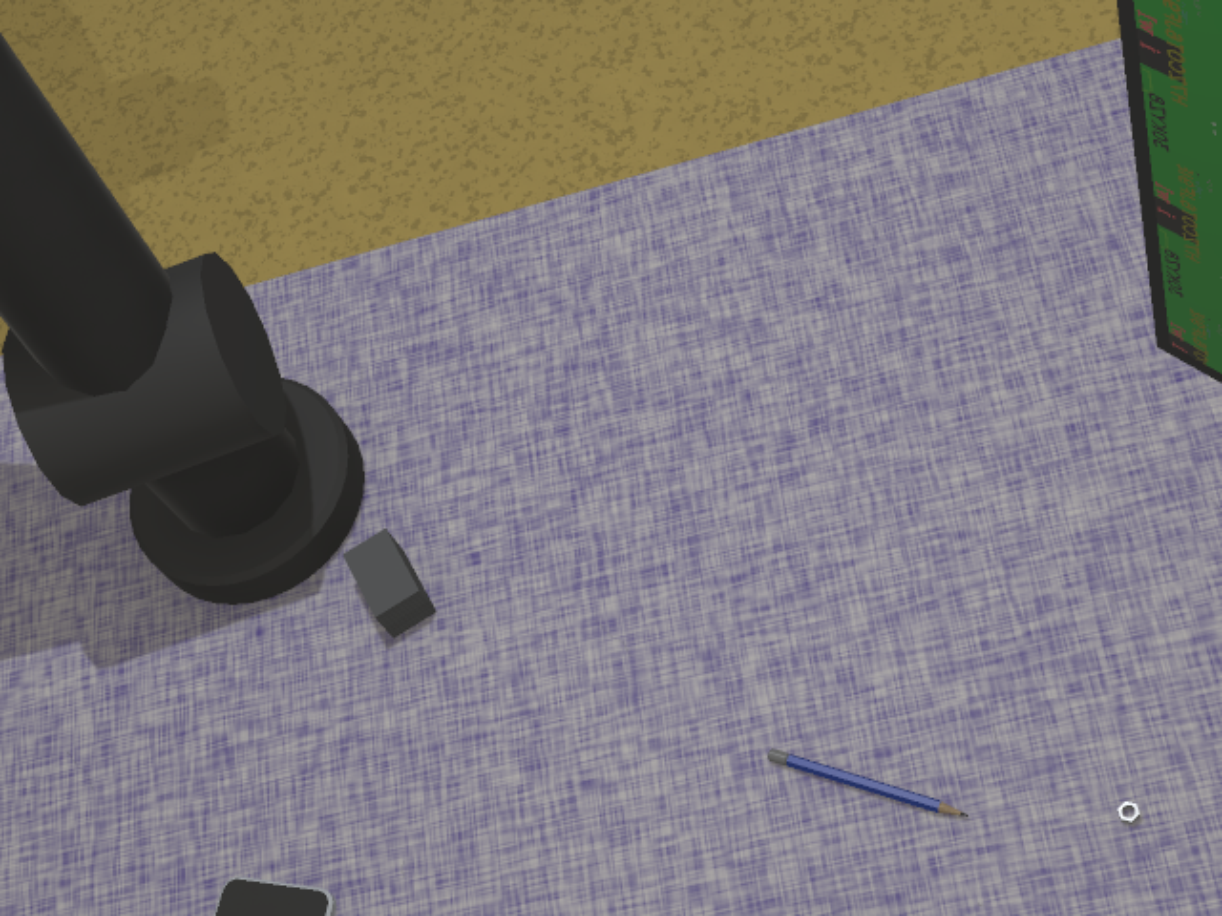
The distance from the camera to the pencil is 112.2cm.
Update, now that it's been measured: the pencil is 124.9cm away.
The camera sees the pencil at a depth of 124.9cm.
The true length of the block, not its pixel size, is 6.2cm.
